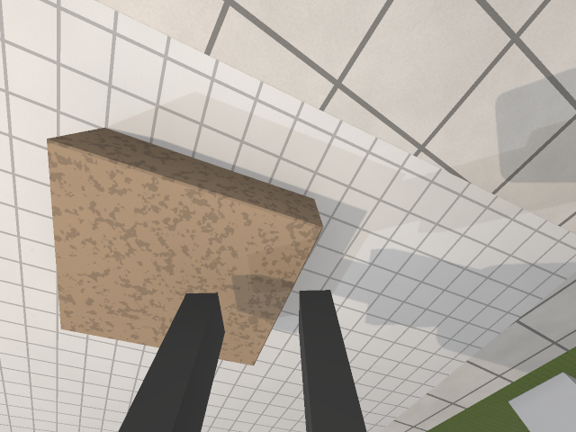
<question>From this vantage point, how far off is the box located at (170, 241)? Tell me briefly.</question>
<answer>The box located at (170, 241) is at a depth of 9.6 cm.</answer>
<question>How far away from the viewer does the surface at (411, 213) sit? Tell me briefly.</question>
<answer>The distance from the camera to the surface at (411, 213) is 12.8 cm.</answer>
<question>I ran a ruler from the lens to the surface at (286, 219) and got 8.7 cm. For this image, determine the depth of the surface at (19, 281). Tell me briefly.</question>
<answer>The camera sees the surface at (19, 281) at a depth of 13.2 cm.</answer>
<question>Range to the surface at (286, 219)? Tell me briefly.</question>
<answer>The camera sees the surface at (286, 219) at a depth of 8.7 cm.</answer>
